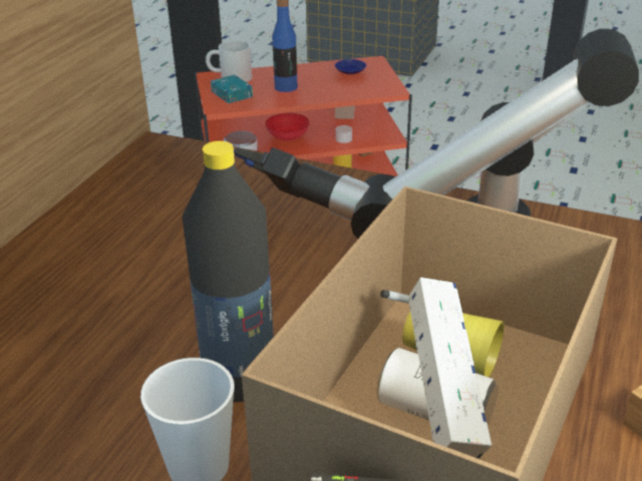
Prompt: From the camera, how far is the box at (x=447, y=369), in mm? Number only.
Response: 865

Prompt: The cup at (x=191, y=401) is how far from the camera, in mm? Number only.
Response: 877

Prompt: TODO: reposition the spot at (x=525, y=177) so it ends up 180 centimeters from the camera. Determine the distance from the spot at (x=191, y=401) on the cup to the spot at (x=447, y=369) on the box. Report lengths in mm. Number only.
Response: 275

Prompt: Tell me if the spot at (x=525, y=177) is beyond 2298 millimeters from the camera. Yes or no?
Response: Yes

